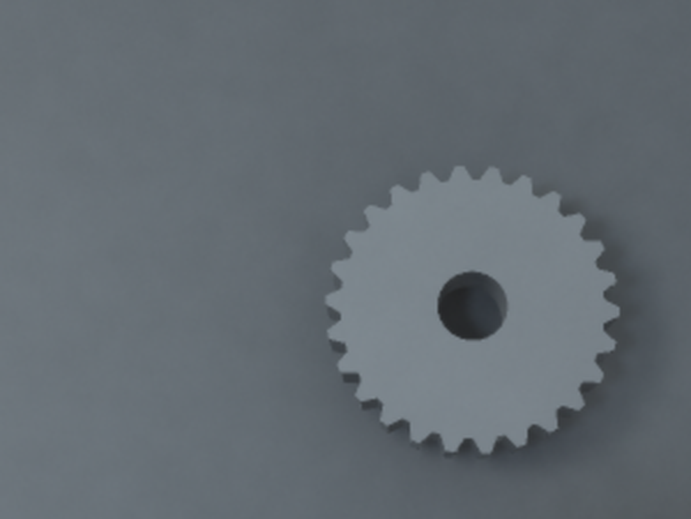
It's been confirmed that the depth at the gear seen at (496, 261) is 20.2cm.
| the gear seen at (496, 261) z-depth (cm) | 20.2 |
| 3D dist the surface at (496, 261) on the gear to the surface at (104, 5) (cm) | 9.1 |
